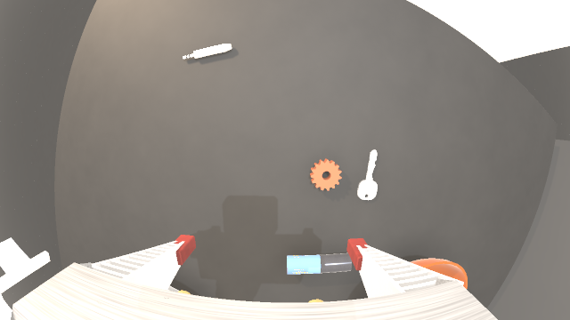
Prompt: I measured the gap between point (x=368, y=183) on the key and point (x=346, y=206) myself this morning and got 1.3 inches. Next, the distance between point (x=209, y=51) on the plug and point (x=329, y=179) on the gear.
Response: Approx. 6.9 inches

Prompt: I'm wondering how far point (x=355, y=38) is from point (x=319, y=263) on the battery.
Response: Approx. 9.4 inches

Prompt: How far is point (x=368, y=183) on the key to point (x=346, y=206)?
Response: 1.3 inches

